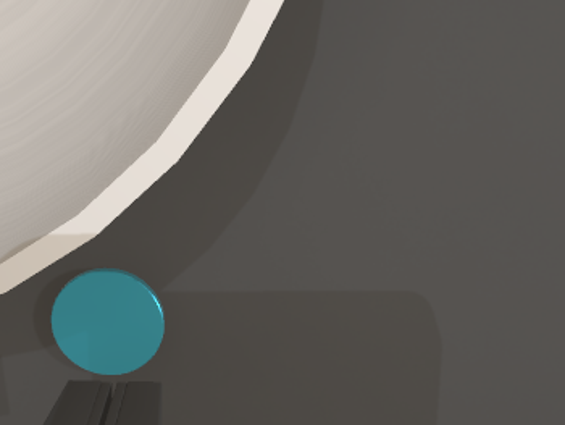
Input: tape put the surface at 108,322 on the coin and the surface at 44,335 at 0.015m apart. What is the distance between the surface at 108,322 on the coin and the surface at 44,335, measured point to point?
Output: 0.015m
